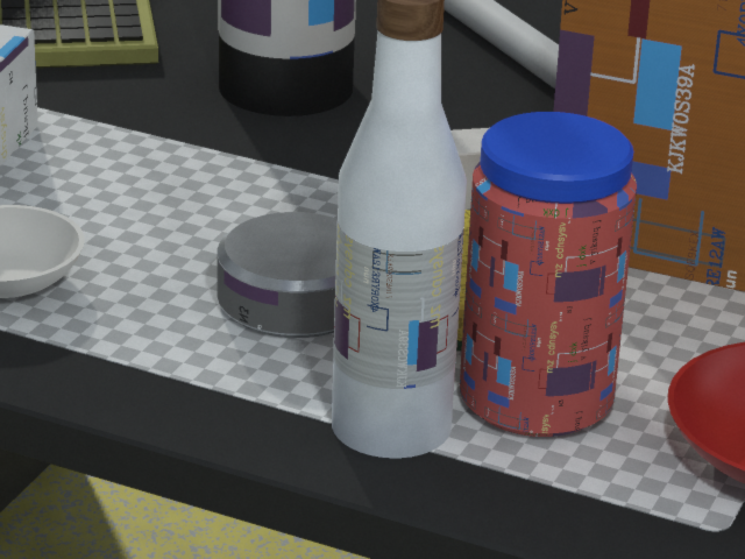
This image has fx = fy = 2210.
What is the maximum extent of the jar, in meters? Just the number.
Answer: 0.16
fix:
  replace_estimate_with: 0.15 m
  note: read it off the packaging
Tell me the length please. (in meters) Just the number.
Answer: 0.15
